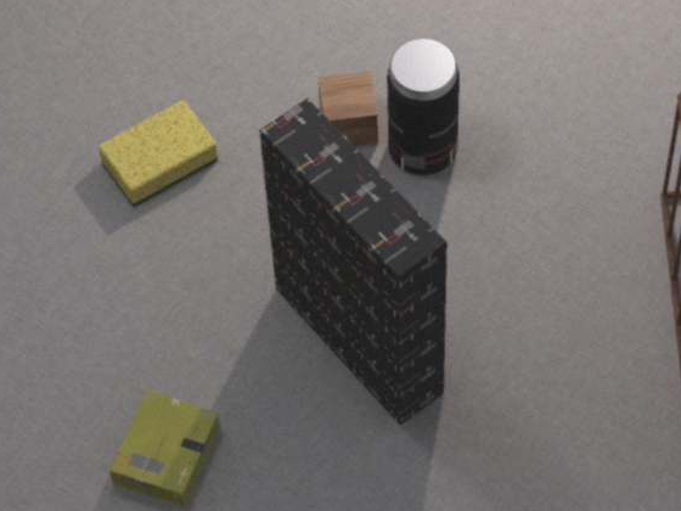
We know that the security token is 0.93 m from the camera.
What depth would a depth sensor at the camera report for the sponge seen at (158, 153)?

roughly 2.42 m

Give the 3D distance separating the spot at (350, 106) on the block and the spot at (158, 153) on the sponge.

roughly 0.2 m

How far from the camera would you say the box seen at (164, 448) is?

roughly 2.25 m

